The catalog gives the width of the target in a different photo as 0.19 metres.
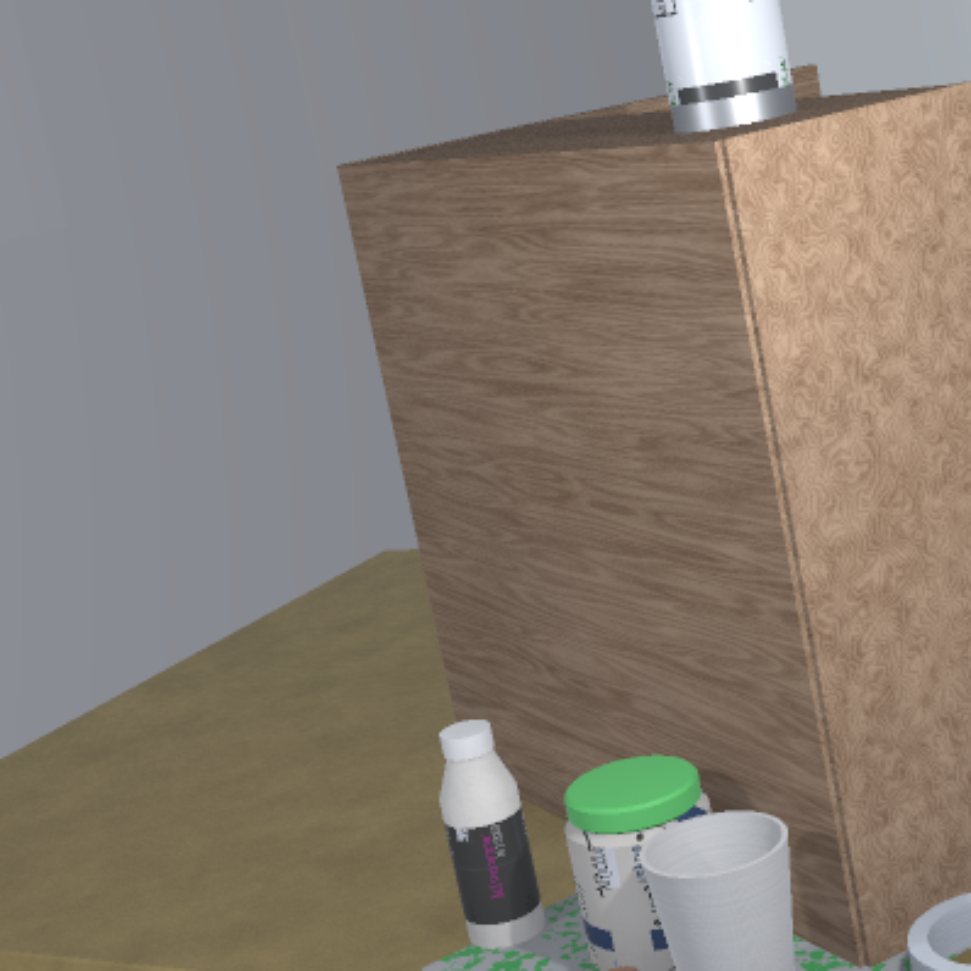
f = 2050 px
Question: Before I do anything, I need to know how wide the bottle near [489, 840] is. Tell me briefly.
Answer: Something like 0.044 metres.

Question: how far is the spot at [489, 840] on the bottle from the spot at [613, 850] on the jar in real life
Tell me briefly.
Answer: Roughly 0.112 metres.

